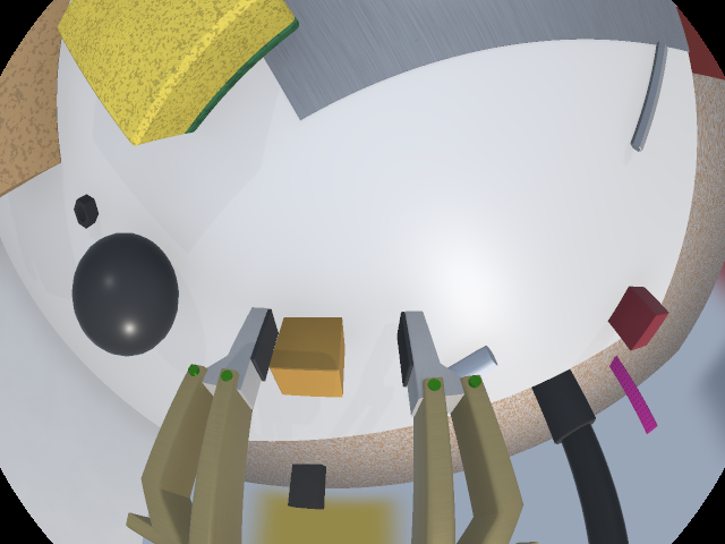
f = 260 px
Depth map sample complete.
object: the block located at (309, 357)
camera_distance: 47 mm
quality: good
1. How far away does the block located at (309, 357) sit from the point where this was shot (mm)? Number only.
47
